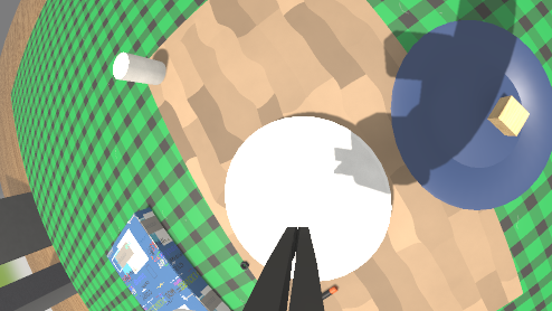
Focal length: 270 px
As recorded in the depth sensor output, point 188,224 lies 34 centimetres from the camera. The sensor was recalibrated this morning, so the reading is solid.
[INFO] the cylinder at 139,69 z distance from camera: 28.3 centimetres.
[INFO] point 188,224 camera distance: 34 centimetres.
